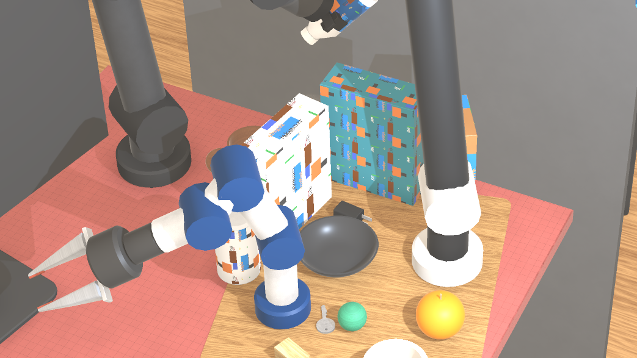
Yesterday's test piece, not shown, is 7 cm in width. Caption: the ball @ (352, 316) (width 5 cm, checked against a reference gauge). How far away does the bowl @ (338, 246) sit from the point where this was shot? 295 cm.
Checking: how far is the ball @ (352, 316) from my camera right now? 275 cm.
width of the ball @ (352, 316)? 5 cm.
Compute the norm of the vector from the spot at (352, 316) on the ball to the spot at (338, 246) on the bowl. 22 cm.
